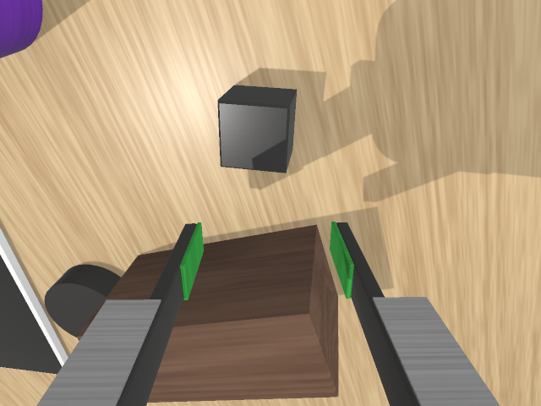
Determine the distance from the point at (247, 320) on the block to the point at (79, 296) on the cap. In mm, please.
133
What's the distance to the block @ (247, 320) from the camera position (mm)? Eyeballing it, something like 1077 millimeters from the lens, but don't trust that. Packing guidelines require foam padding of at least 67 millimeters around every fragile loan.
140
